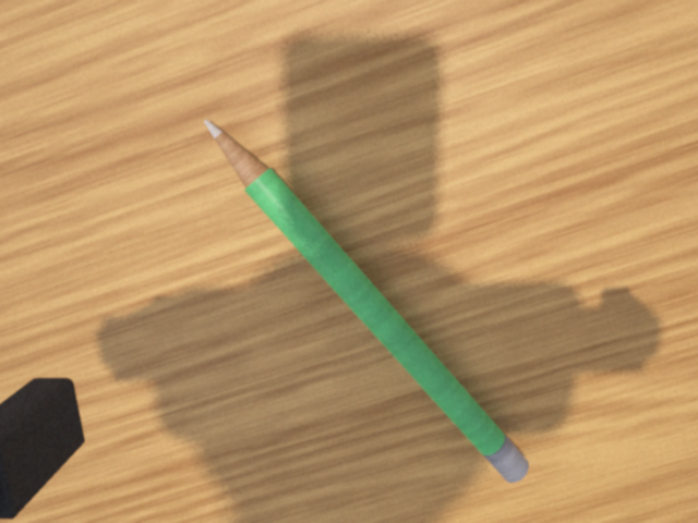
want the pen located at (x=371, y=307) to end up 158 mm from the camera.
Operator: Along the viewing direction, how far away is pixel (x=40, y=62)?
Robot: 136 mm
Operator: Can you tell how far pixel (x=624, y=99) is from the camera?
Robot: 131 mm
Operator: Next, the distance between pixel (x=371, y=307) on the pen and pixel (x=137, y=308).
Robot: 63 mm
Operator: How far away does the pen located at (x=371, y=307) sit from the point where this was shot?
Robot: 141 mm
